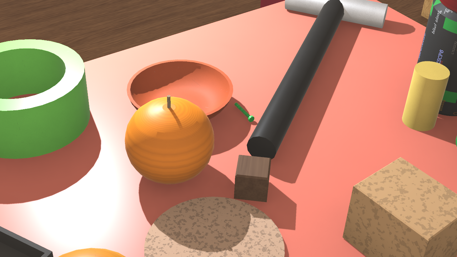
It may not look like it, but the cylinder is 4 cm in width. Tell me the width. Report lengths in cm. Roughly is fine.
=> 4
